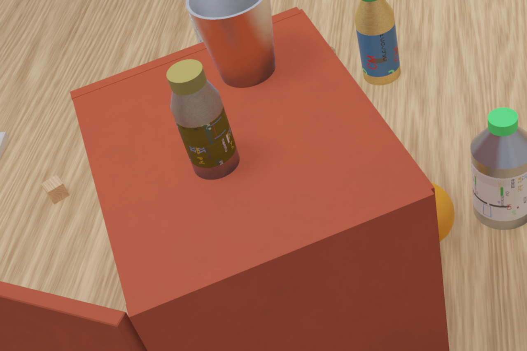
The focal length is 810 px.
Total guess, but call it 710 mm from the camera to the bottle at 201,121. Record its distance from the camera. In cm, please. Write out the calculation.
True size ≈ 4.1 cm
Edges: (177, 127), (224, 111)
Apparent size = √((224 − 177)² + (127 − 111)²) = 50 px
Depth = focal length × true size ÷ apparent size = 810 × 4.1 ÷ 50 = 66.4 cm
